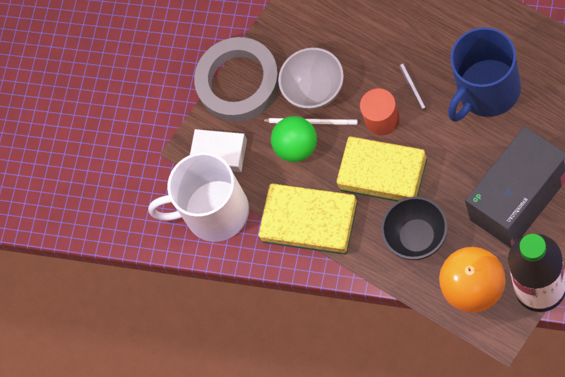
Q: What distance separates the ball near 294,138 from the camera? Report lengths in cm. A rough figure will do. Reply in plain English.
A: The z-distance from the camera to the ball near 294,138 is 249 cm.
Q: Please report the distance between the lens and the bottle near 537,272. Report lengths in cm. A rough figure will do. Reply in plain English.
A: The distance between the lens and the bottle near 537,272 is 228 cm.
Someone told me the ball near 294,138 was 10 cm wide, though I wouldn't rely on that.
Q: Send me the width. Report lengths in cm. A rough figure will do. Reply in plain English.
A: The width across the ball near 294,138 works out to 6 cm.
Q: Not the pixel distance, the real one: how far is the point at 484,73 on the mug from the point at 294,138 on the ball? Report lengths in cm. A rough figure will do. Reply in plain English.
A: The distance from the point at 484,73 on the mug to the point at 294,138 on the ball is 27 cm.
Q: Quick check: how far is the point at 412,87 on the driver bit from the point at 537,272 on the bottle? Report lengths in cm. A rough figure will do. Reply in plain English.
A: A string stretched from the point at 412,87 on the driver bit to the point at 537,272 on the bottle would measure 36 cm.
